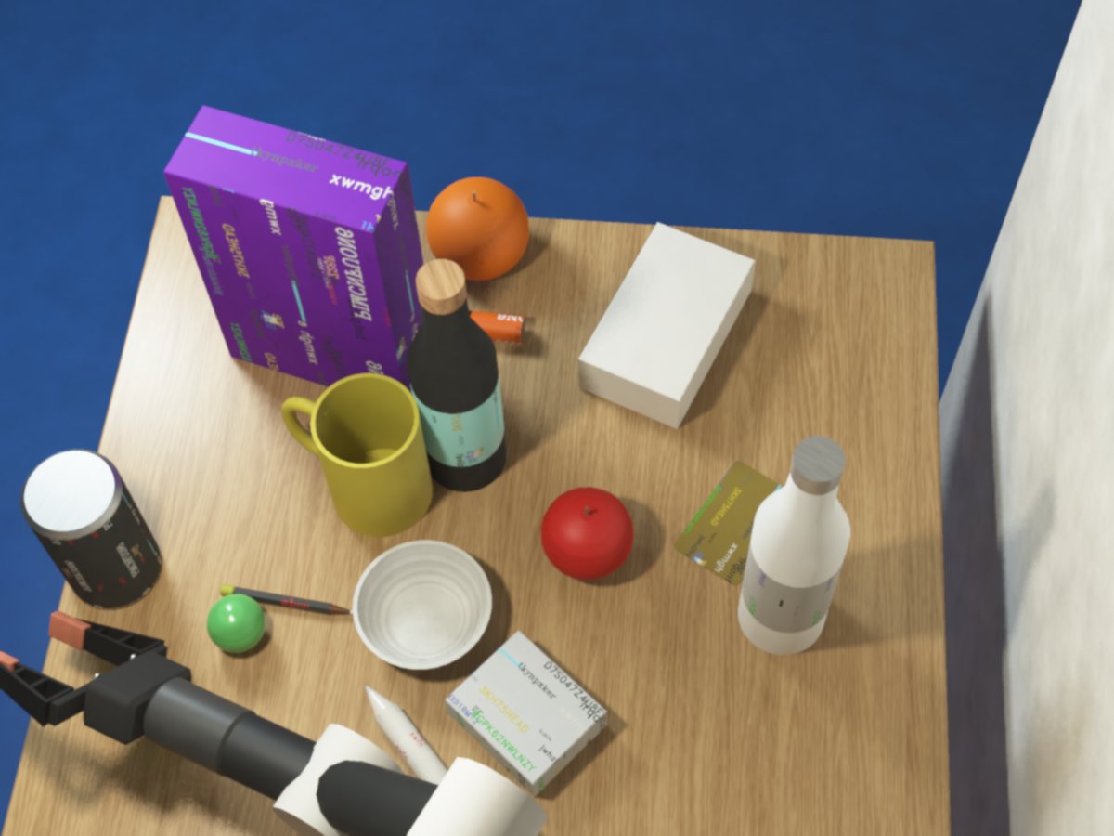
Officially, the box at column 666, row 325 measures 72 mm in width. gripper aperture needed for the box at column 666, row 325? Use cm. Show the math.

Real size ≈ 7.2 cm, as given
So the width is 7.2 cm.
